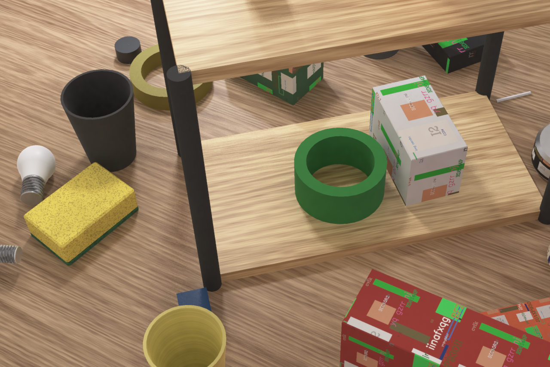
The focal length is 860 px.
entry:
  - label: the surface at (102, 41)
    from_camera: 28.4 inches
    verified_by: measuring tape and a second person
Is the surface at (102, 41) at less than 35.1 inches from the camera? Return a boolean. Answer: True
